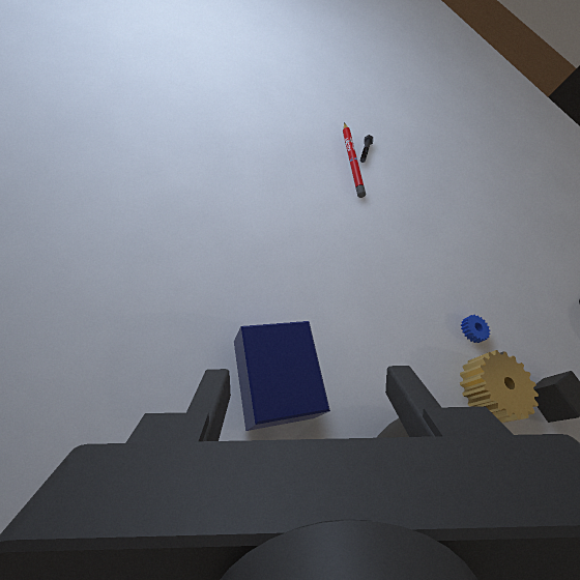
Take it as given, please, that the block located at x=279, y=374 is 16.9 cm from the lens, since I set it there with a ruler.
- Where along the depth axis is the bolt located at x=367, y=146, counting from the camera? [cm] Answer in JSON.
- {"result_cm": 30.7}
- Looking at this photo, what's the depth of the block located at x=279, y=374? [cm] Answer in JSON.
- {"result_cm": 16.9}
